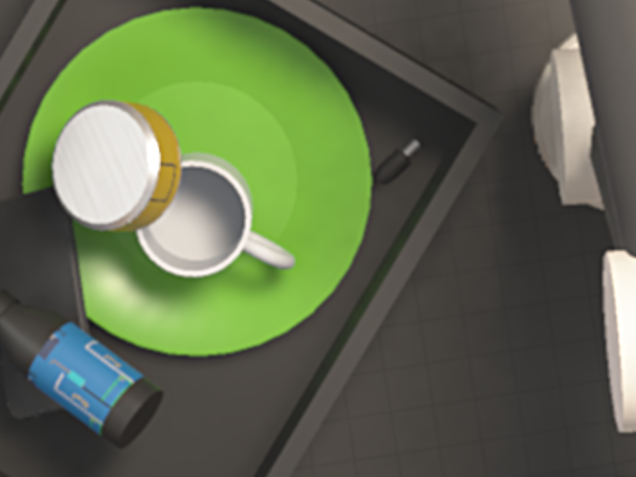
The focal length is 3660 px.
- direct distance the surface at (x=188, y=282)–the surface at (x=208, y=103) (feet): 0.4
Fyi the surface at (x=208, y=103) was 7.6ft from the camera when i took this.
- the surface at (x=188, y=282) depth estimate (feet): 7.6
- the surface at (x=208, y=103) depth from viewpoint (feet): 7.6
